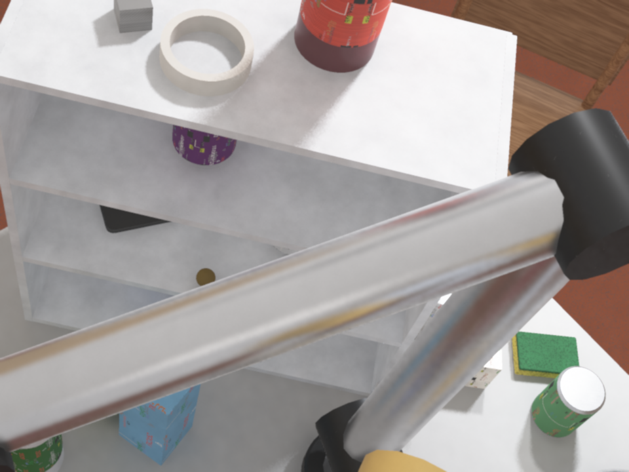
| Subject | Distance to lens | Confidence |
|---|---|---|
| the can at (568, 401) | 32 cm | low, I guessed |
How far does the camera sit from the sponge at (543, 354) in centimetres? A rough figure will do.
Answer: 152 cm
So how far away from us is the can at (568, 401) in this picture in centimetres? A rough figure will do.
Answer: 139 cm
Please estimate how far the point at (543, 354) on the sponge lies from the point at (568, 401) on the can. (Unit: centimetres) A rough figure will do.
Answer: 14 cm
